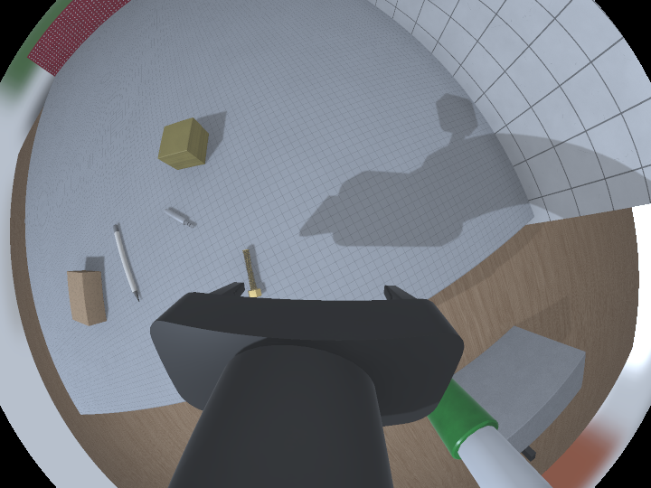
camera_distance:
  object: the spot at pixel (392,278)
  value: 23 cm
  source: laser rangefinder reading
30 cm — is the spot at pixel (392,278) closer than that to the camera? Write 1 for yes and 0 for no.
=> 1
